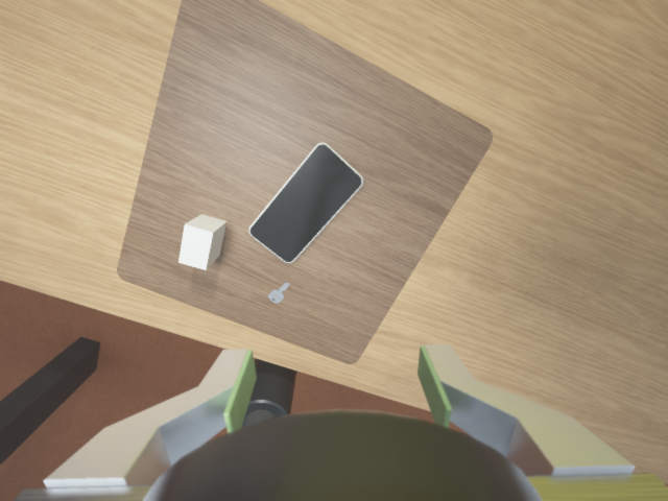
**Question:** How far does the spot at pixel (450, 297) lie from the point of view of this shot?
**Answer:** ~44.7 centimeters

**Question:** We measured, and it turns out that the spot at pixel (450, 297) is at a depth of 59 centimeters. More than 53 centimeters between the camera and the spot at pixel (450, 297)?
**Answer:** yep

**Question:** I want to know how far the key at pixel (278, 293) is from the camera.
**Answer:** ~57.9 centimeters

